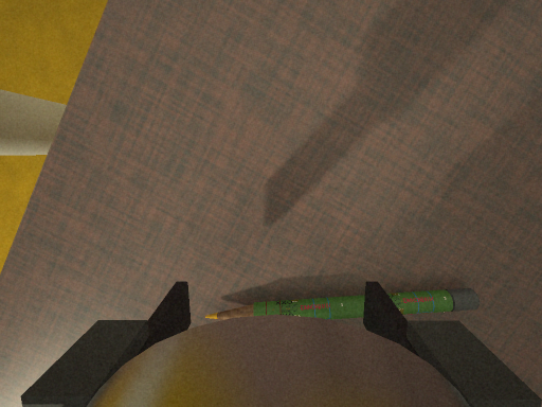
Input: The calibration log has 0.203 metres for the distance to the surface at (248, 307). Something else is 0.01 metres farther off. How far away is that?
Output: Going by the figure you gave, it's 0.213 metres.
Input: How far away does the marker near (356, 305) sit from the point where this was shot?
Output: The camera is separated from the marker near (356, 305) by 0.198 metres.
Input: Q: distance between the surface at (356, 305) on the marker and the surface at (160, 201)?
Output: The direct distance between the surface at (356, 305) on the marker and the surface at (160, 201) works out to 0.159 metres.
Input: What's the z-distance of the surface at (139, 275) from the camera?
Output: Seen from the camera, the surface at (139, 275) lies at a depth of 0.208 metres.
